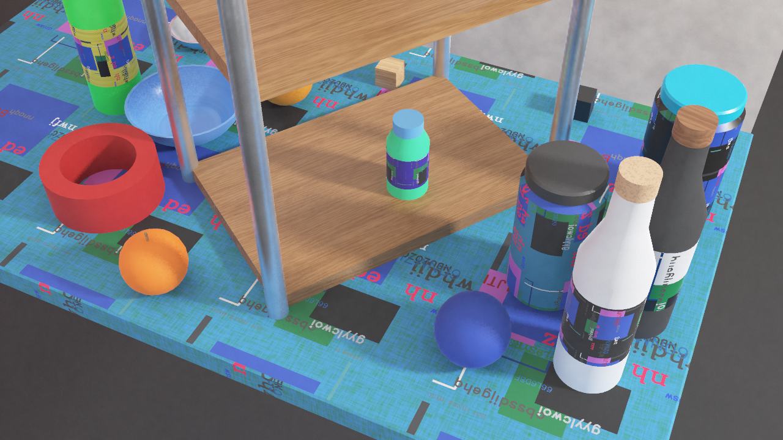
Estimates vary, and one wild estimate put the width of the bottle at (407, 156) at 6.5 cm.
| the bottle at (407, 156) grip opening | 4.2 cm |
